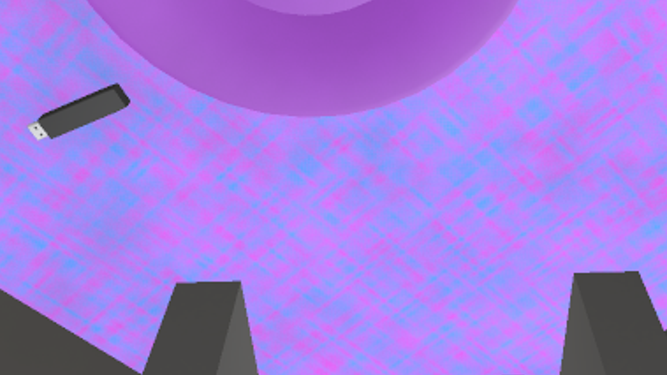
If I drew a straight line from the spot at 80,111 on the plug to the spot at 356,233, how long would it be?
It's about 5.5 inches.
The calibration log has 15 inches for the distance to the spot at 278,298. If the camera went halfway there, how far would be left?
It works out to 7.5 inches.
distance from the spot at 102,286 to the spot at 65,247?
I get 1.1 inches.
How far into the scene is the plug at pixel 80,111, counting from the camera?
The camera is 12.5 inches from the plug at pixel 80,111.
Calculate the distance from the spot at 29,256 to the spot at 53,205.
Straight line: 1.4 inches.
